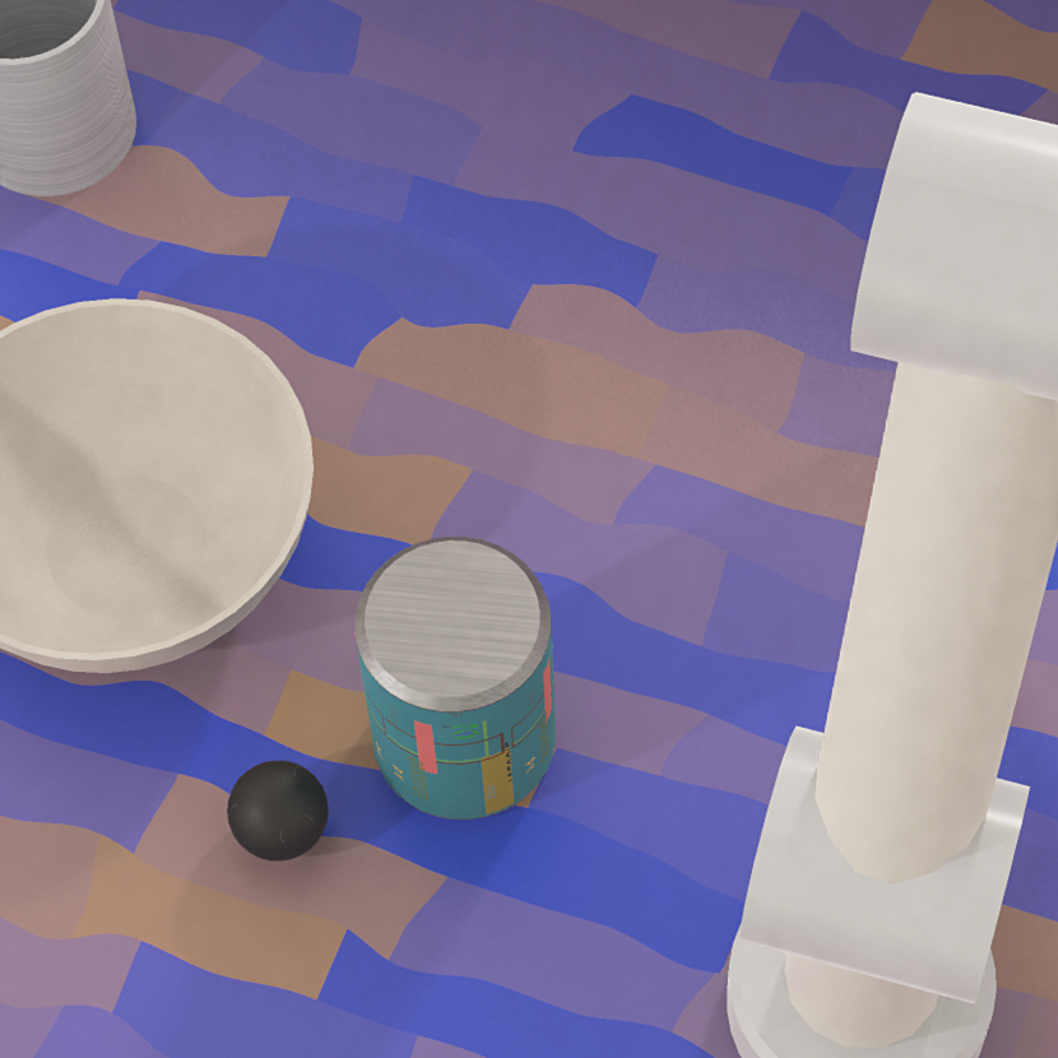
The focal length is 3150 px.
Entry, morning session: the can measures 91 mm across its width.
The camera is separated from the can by 1486 mm.
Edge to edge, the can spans 91 mm.
